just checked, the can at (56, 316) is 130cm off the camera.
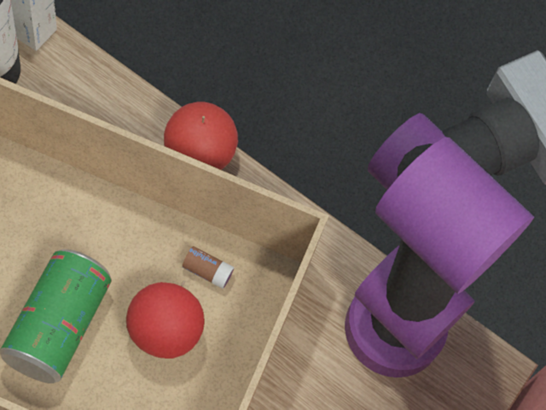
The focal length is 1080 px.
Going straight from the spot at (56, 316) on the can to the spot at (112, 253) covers 15.6cm.
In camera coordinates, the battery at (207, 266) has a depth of 140.5cm.
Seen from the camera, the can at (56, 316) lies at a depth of 130cm.
